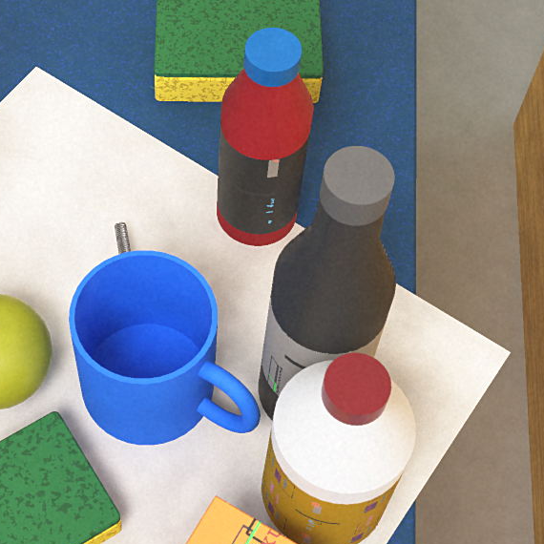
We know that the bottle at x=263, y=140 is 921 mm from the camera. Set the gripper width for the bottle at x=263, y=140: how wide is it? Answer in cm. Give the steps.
Distance: about 92.1 cm, as given
Edges: (221, 130), (308, 143)
Apparent size = sqrt((308 - 221)^2 + (143 - 130)^2) = 88 px
Focal length: about 1170 px
Real size = distance * apparent size / focal length = 92.1 * 88 / 1170 = 6.9 cm
